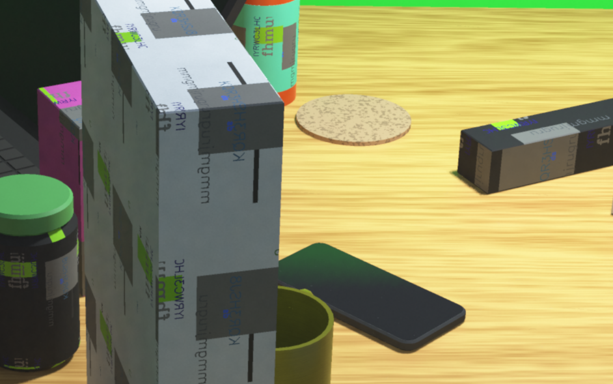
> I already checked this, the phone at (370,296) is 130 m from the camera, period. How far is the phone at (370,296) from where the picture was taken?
About 126.9cm, going by the photo. Is 130 m a typo?
